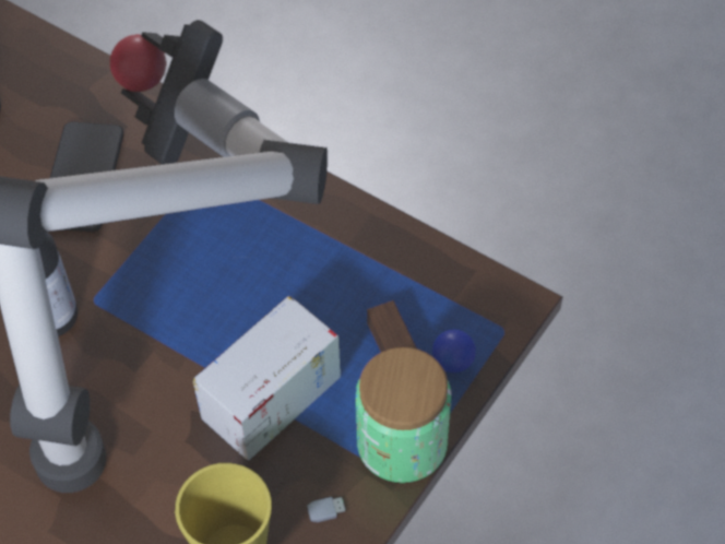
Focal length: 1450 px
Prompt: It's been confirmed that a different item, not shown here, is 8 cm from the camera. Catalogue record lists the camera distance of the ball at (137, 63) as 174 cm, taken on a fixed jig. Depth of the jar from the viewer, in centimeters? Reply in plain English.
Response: 158 cm from the camera.

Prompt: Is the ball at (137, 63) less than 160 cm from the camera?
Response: No.

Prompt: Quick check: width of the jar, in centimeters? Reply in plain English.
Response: 10 cm

